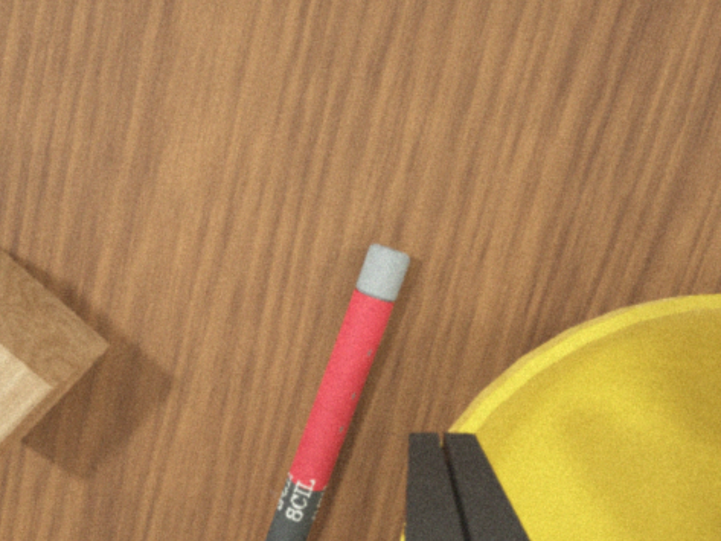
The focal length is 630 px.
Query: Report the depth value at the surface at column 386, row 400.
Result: Close to 7.1 inches.
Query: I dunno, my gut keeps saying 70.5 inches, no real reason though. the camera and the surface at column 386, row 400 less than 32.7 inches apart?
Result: yes
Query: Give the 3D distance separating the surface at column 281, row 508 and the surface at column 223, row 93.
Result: 4.5 inches
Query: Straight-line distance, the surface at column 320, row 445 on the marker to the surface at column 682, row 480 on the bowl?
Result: Just about 4.3 inches.
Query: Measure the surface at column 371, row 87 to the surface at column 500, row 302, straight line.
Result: ~2.7 inches
